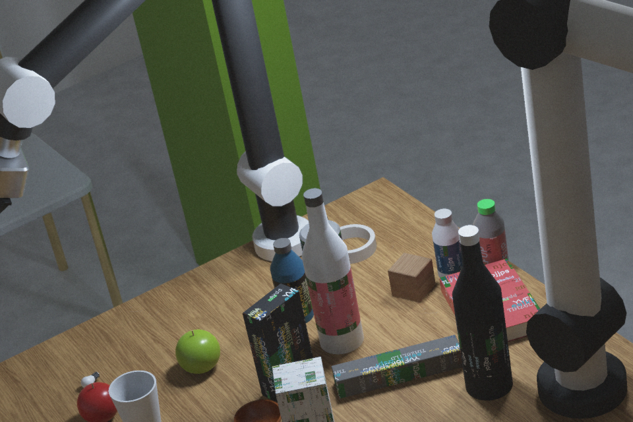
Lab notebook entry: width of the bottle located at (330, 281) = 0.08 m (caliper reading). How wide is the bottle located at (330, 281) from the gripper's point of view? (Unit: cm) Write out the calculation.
Real size = 8.0 cm (given)
No estimate is needed, so the answer is 8.0 cm.
